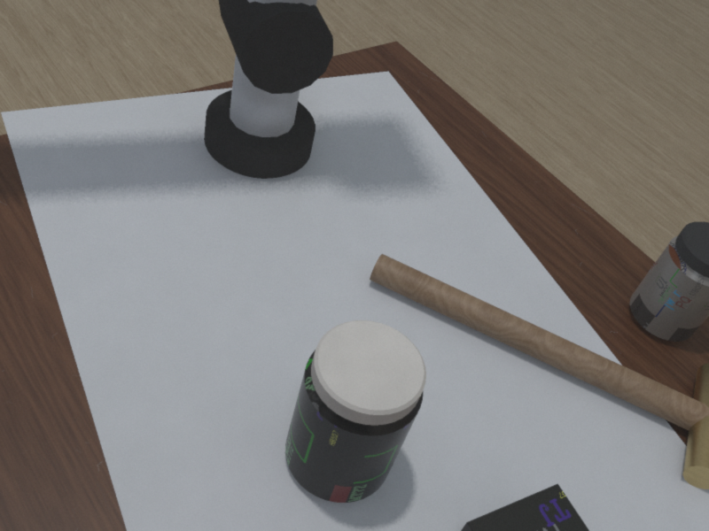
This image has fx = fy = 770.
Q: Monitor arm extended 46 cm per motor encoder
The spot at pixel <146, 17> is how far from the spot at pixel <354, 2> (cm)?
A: I'd say 69.3 cm.
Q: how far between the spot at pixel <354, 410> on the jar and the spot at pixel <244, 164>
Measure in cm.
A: Somewhere around 33.7 cm.
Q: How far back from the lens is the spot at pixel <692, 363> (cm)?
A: About 67.8 cm.
